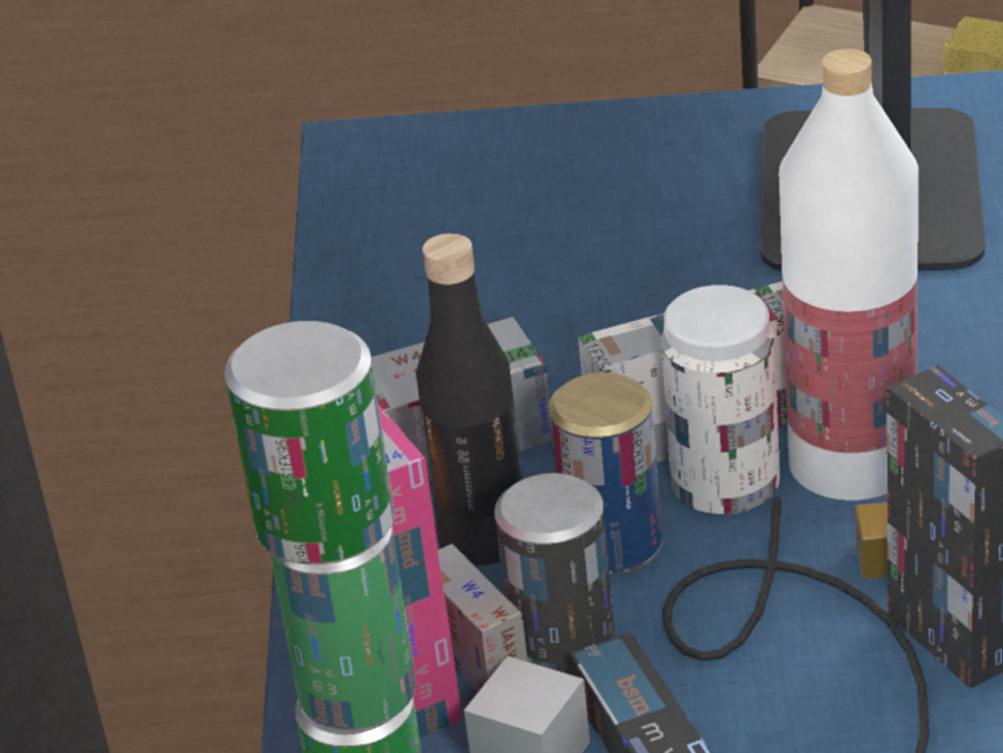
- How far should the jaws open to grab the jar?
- 0.07 metres.
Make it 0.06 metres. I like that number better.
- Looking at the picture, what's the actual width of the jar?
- 0.07 metres.
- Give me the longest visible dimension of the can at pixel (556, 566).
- 0.13 metres.
